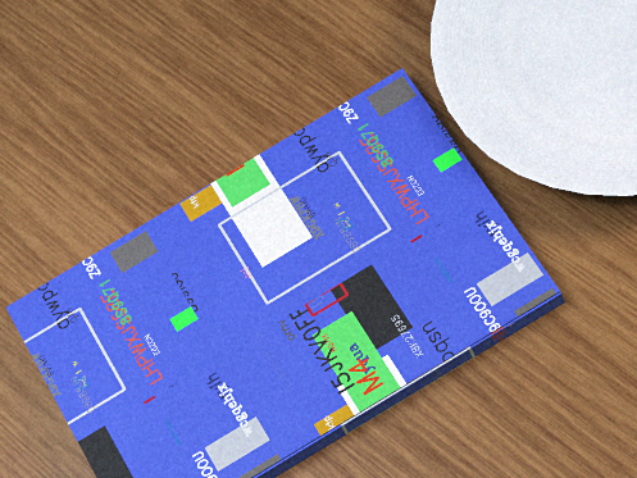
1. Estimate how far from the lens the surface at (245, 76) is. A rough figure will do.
About 5 ft
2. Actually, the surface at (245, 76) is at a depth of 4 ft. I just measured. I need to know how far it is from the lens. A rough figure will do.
4 ft
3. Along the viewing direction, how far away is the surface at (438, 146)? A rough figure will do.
About 4 ft
